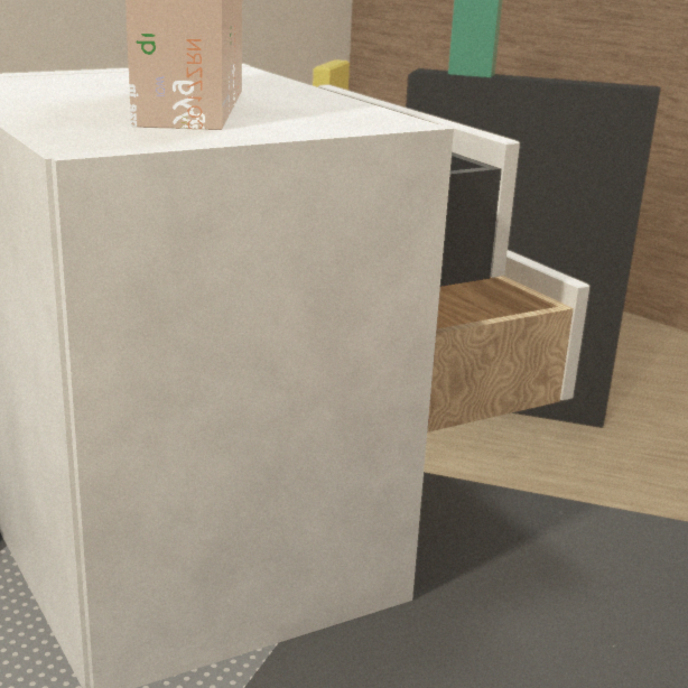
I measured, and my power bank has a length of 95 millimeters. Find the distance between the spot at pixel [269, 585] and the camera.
Around 762 millimeters

